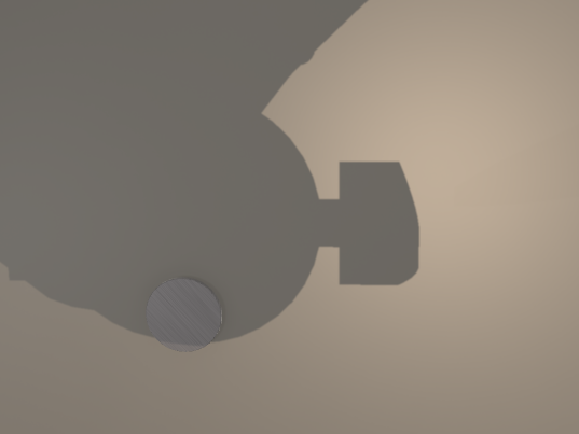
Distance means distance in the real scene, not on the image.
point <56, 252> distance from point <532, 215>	15.7 centimeters
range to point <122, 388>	21.3 centimeters
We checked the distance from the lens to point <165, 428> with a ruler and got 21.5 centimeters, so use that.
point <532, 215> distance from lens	19 centimeters
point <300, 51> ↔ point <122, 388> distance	13 centimeters
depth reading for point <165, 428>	21.5 centimeters
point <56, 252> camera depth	20.7 centimeters
